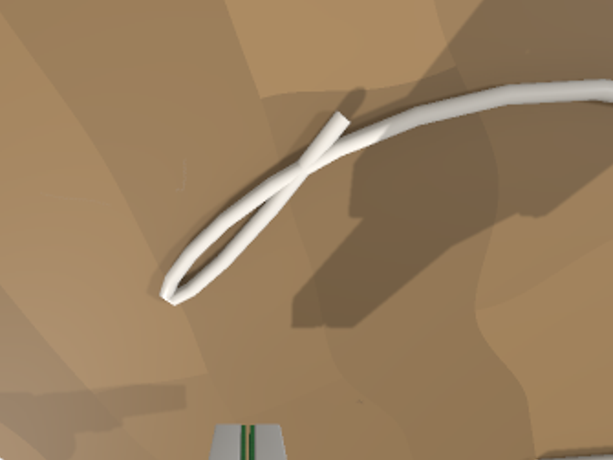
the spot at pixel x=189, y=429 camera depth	6.3 inches
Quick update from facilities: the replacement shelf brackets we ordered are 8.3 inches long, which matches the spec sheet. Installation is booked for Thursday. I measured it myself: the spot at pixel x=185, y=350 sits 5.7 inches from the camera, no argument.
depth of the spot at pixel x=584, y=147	5.2 inches
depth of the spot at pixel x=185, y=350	5.7 inches
